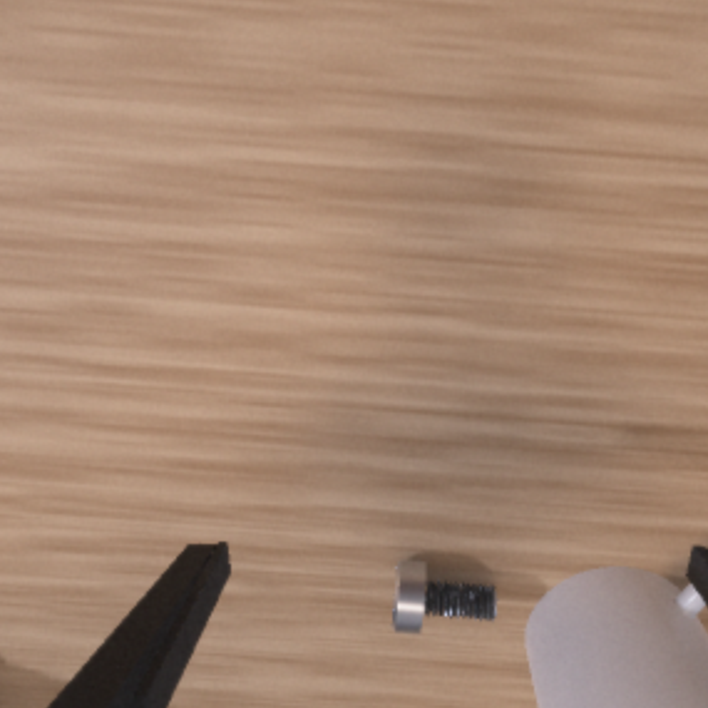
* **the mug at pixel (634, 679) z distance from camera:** 18.2 centimeters
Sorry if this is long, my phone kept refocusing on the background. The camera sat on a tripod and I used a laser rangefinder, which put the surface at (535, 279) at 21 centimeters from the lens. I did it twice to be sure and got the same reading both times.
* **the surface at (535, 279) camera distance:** 21 centimeters
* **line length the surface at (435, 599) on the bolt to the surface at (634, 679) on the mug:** 8 centimeters
